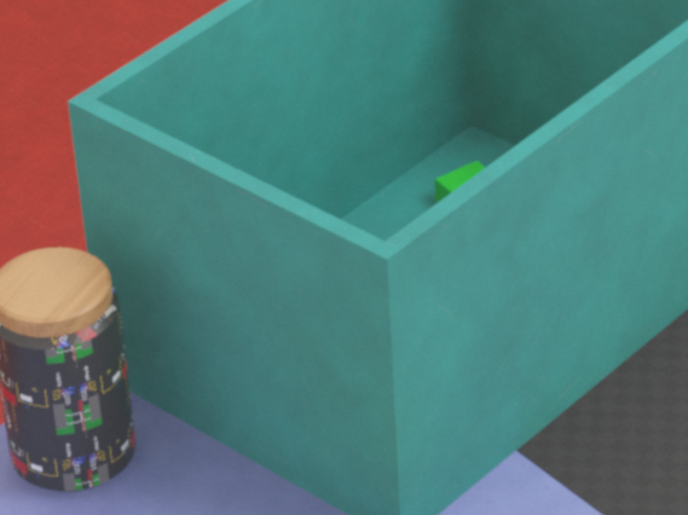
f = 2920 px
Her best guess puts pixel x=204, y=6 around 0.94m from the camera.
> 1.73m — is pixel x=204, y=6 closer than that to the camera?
No
